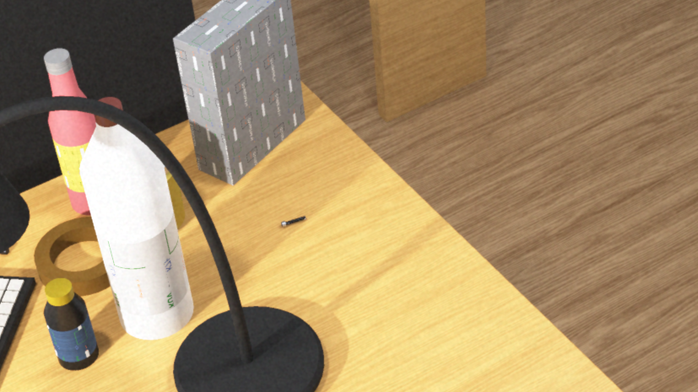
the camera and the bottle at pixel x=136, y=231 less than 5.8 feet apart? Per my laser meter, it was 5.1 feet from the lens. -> Yes
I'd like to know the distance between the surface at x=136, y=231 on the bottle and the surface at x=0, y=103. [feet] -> 2.5 feet
